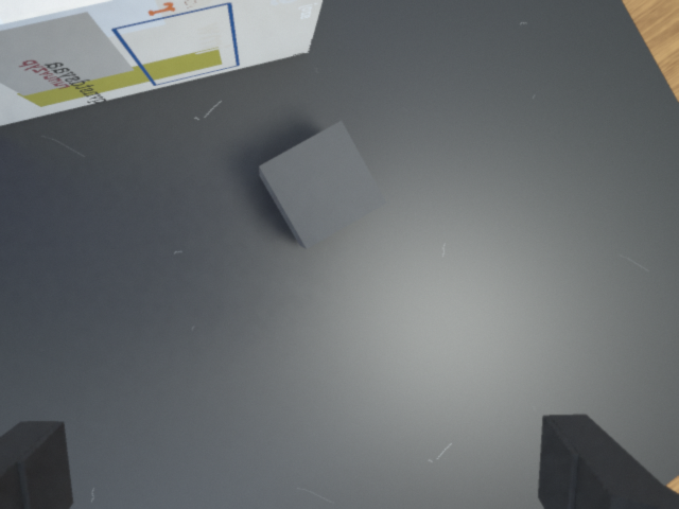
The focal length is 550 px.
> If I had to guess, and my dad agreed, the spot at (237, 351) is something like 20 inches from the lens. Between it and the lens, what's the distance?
Somewhere near 9.9 inches.
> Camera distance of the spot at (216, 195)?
About 9.7 inches from the camera.
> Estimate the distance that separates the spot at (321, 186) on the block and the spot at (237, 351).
3.5 inches
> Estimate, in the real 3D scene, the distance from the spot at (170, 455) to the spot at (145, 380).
Roughly 1.4 inches in a straight line.
